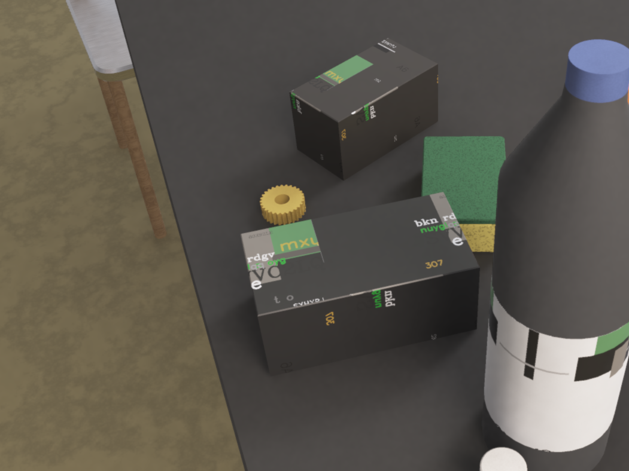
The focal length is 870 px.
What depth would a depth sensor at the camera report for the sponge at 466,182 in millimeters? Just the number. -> 761
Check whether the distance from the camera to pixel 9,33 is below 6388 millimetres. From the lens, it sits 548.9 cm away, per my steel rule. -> yes
